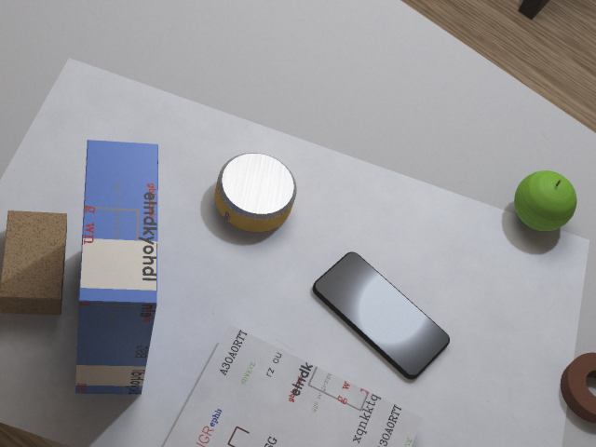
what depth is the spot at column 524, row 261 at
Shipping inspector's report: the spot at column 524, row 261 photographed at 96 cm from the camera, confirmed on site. The distance from the camera to the spot at column 524, row 261 is 96 cm.
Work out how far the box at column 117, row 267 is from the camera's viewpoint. Relative to the camera, the box at column 117, row 267 sits at a depth of 69.2 cm.
